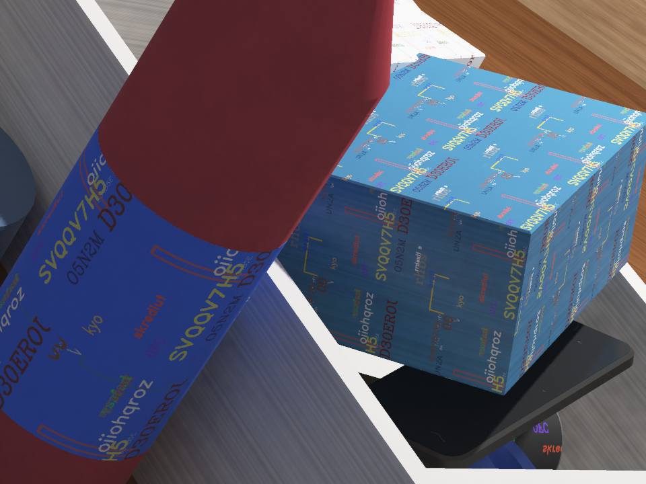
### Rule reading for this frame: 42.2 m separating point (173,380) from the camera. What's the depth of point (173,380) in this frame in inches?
That 42.2 m doesn't fit this picture. I'd estimate 42.2 inches.

